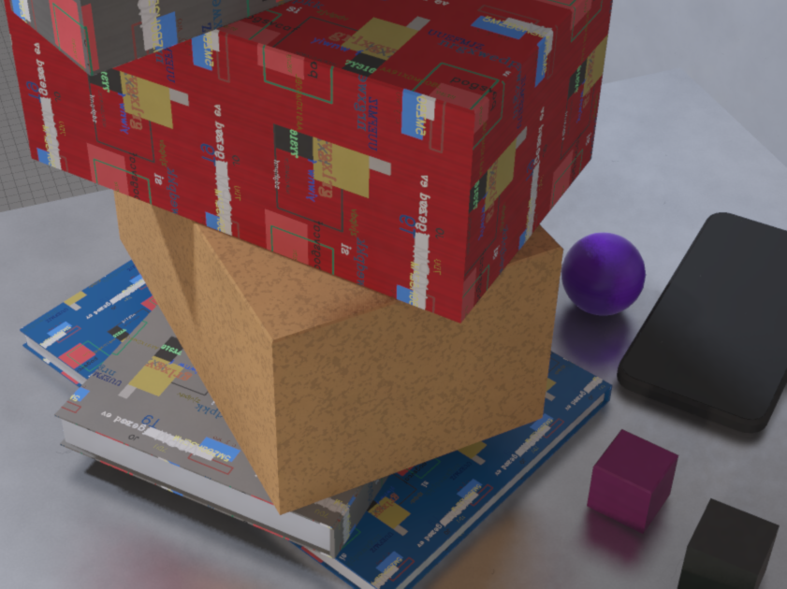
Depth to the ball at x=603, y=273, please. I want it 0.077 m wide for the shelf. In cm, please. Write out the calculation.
Actual size ≈ 3.9 cm
Opposite edges: (565, 292), (640, 255)
Size in pixels = sqrt((640 - 565)^2 + (292 - 255)^2) = 84 px
Focal length ≈ 1390 px
Depth = focal length * actual size / size in pixels = 1390 * 3.9 / 84 = 64.5 cm
